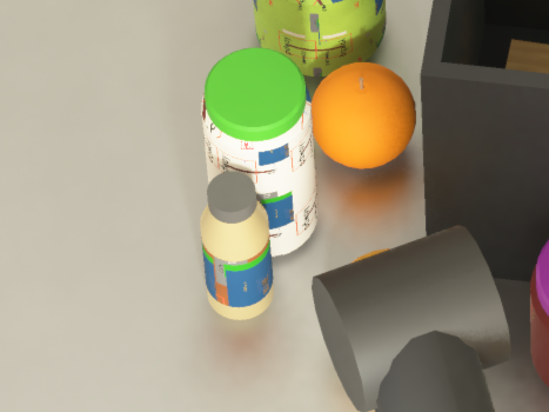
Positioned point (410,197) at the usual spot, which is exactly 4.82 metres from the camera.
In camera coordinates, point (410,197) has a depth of 4.82 metres.
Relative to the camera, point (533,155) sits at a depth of 4.6 metres.
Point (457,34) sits 4.65 metres from the camera.
